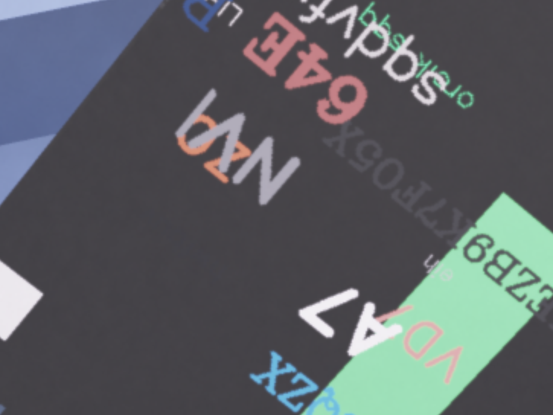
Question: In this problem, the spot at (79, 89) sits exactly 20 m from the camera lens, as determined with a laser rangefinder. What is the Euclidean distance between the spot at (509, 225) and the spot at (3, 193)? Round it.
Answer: That's roughly 0.29 m.

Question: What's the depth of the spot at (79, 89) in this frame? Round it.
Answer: I think there's been a mix-up: it looks like 0.46 m, not 20 m.

